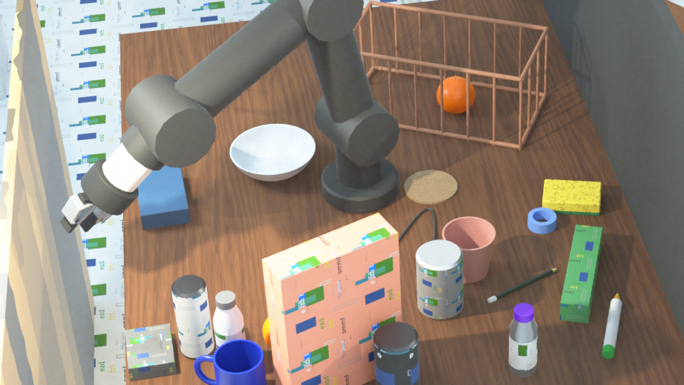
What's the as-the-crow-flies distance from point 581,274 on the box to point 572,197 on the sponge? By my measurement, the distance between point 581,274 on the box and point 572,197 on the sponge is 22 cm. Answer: 22 cm.
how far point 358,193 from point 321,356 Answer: About 48 cm.
